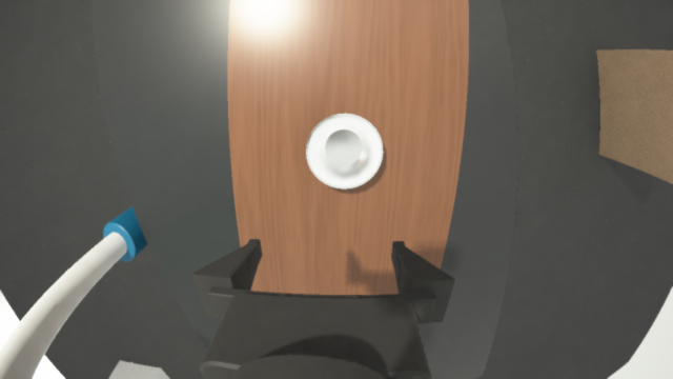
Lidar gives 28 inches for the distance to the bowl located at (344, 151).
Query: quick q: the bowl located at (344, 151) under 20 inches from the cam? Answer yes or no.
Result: No.
